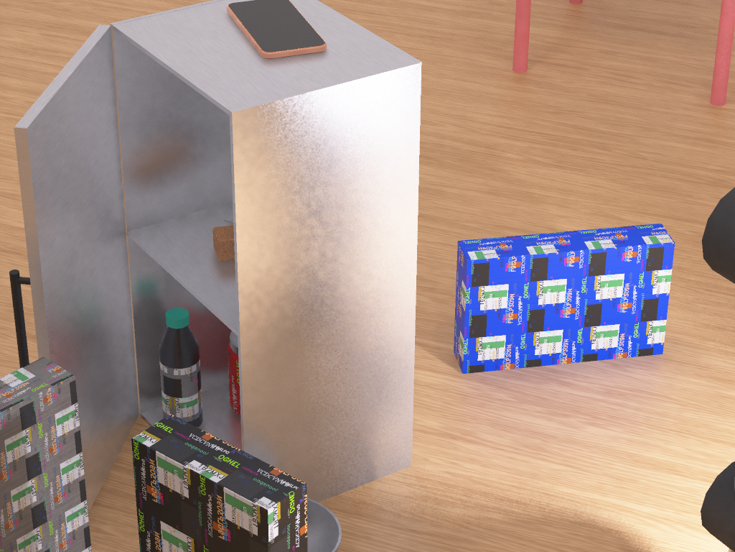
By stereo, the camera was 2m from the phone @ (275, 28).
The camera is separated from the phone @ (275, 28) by 2m.
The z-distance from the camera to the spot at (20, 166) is 1.8m.
